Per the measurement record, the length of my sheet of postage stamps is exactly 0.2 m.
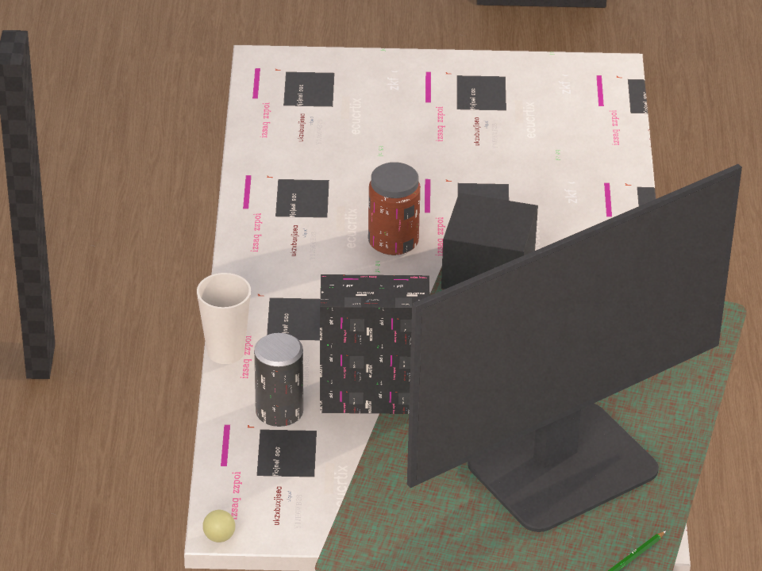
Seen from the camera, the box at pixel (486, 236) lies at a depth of 3.88 m.
